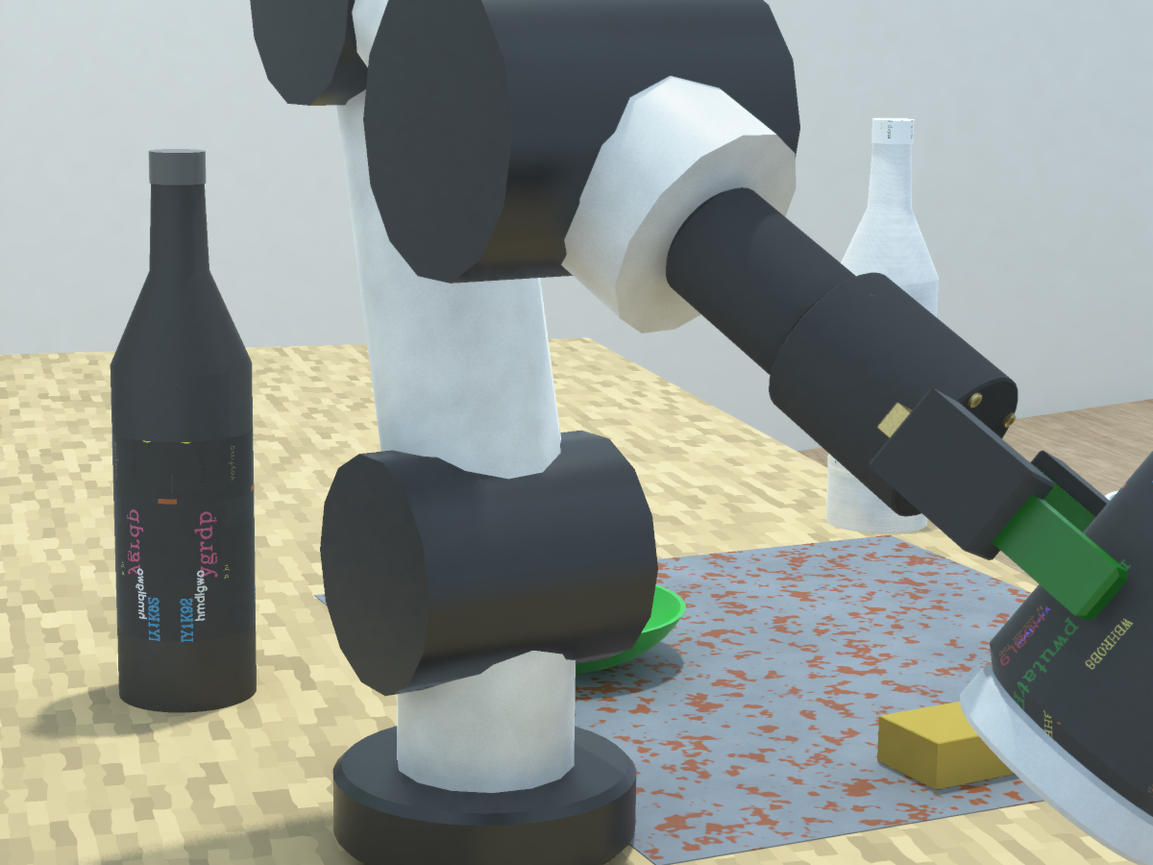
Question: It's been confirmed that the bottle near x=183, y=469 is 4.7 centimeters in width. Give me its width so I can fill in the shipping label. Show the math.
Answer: Actual span ≈ 4.7 cm (as stated)
So the width is 4.7 cm.
